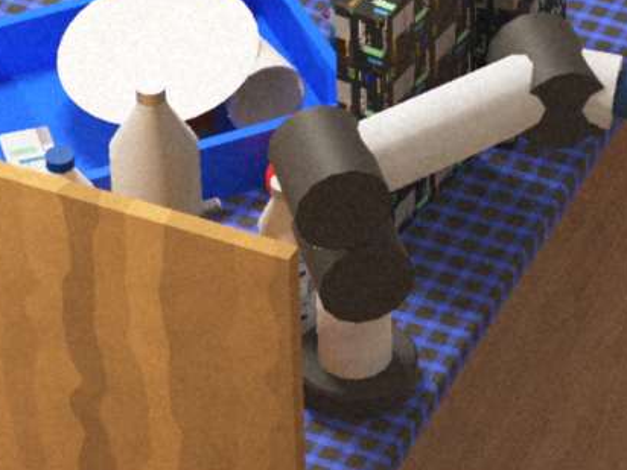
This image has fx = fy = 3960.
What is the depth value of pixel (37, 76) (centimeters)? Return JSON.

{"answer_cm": 434}

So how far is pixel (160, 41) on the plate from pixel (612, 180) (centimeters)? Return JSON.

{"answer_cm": 130}

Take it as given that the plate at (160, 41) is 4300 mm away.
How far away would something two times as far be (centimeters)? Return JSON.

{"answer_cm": 860}

